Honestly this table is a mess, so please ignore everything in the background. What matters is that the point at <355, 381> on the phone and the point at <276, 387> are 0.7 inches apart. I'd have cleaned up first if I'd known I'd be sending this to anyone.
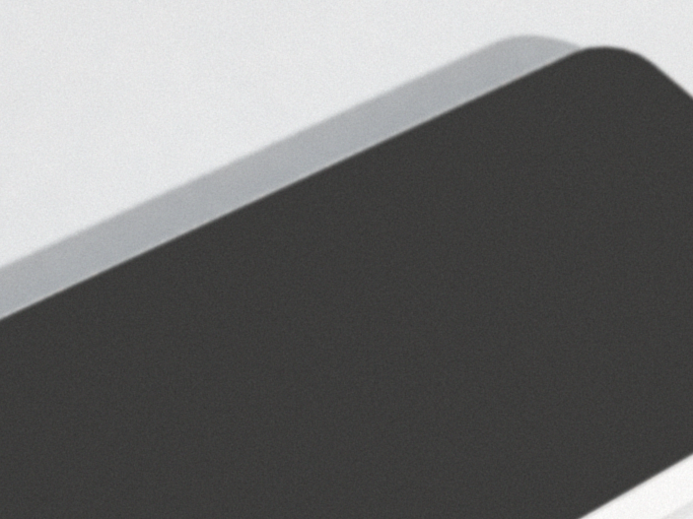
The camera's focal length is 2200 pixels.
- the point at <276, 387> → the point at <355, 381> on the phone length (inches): 0.7
